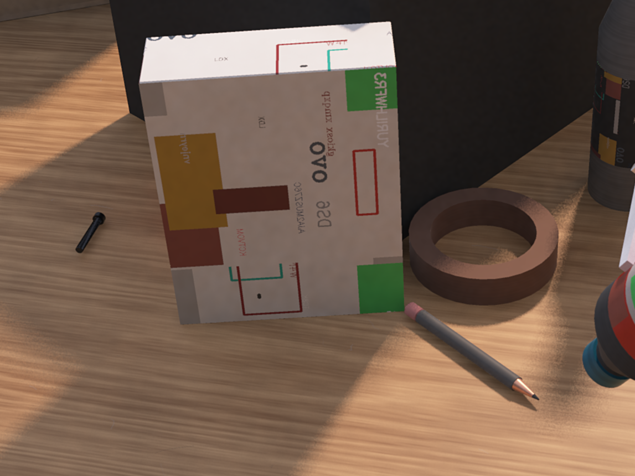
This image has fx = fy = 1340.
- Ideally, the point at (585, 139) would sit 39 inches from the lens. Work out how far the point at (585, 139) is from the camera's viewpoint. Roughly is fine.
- About 43 inches.
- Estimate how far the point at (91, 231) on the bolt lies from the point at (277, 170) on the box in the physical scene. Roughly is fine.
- About 9 inches.
